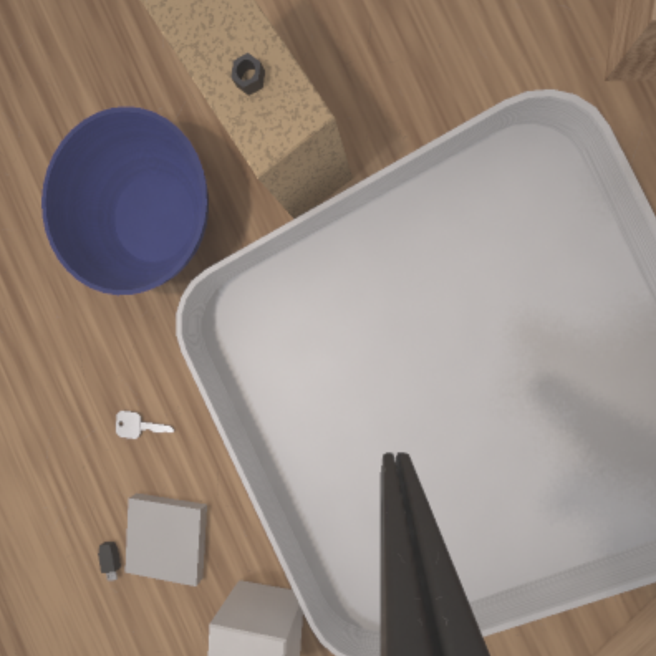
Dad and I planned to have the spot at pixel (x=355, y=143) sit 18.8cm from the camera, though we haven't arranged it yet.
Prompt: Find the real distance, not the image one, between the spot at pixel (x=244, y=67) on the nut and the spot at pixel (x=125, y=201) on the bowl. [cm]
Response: 13.7

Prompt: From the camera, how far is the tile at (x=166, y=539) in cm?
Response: 26.6

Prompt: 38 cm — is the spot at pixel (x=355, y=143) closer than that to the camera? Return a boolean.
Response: True

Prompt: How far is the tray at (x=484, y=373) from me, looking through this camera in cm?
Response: 24.1

